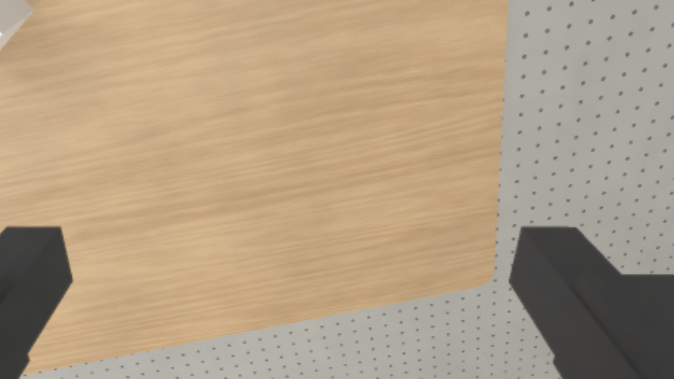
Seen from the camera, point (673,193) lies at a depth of 33.3 cm.
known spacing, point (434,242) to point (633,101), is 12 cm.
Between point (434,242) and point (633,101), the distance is 12 cm.
